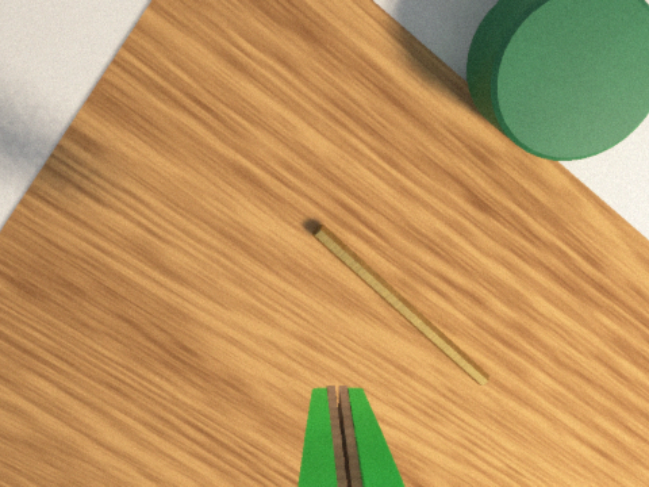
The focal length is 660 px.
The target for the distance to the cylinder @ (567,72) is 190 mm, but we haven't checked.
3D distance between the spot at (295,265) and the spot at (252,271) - 14 mm
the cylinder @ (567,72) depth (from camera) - 159 mm
